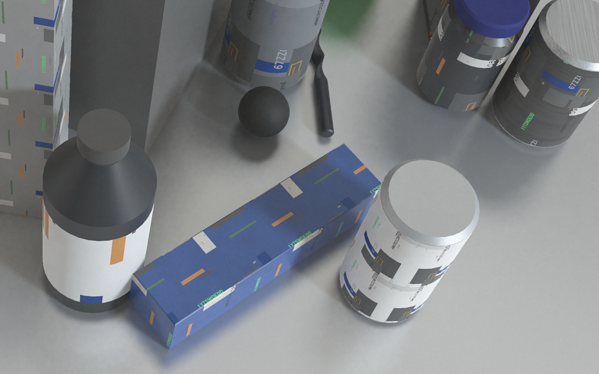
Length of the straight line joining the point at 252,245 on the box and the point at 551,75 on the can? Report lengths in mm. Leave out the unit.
269

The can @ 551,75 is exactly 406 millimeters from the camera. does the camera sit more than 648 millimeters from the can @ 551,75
nope

